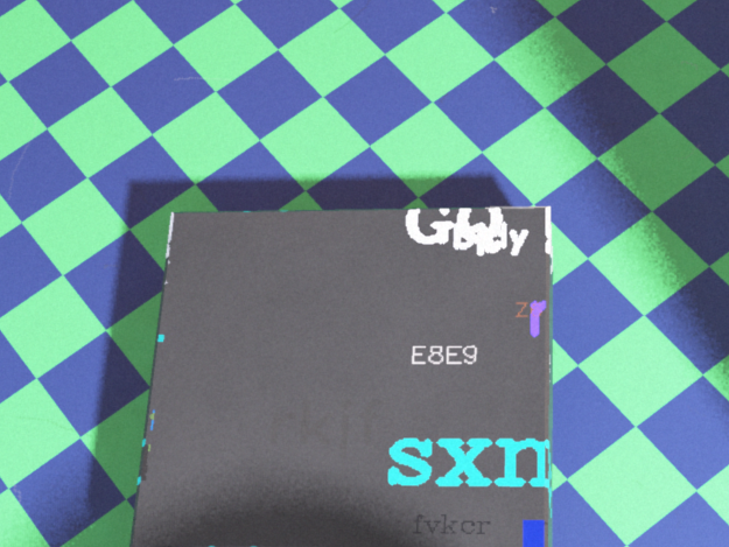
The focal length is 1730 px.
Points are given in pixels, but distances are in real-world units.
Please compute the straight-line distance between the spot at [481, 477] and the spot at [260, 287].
64 millimetres
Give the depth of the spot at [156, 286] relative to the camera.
401 millimetres
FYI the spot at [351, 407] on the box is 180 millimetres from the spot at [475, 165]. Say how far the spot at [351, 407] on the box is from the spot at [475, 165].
180 millimetres
